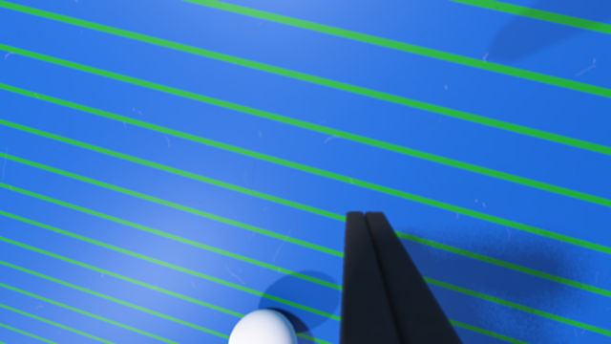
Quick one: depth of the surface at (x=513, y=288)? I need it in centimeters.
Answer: about 16.3 cm
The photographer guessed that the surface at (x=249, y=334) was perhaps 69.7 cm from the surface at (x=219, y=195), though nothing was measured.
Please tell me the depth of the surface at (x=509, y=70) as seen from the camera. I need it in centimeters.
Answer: about 13.1 cm
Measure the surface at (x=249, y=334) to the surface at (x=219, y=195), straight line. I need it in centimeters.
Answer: about 7.8 cm
